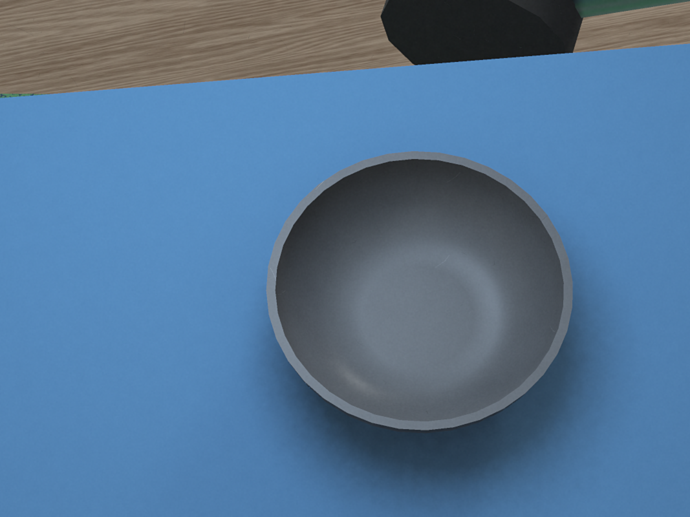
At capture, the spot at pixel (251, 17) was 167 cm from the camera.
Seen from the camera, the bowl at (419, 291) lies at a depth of 58 cm.
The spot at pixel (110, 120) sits 60 cm from the camera.
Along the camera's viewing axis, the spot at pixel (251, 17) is 167 cm out.
